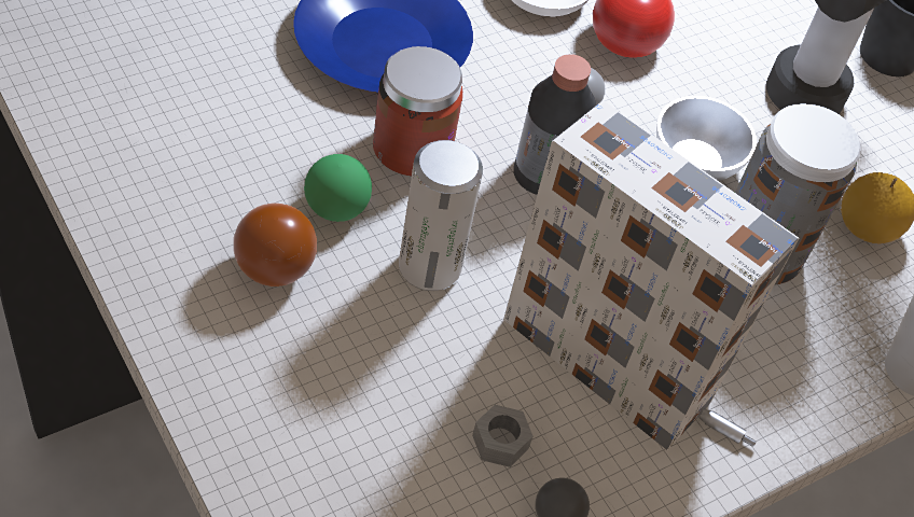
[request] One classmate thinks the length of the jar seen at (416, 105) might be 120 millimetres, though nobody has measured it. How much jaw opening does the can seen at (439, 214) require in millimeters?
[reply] 52
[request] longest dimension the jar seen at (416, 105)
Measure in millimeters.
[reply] 112
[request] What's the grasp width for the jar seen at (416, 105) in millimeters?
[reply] 69
